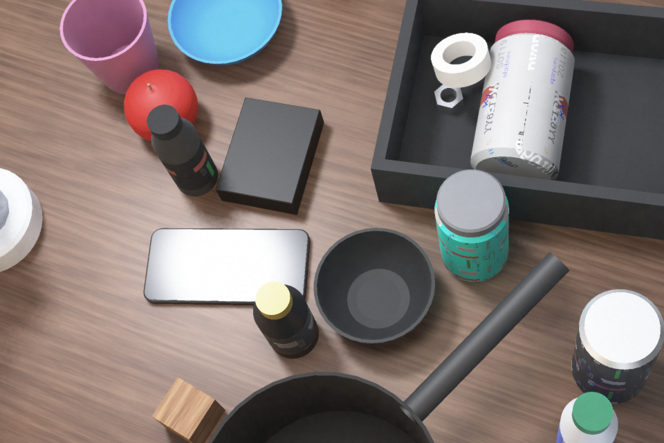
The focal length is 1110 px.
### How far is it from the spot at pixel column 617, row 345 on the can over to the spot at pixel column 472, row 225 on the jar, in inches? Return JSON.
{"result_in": 6}

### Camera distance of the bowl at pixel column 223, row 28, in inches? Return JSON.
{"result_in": 46.5}

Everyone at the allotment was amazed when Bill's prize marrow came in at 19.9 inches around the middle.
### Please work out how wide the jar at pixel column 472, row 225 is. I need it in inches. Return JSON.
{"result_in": 2.4}

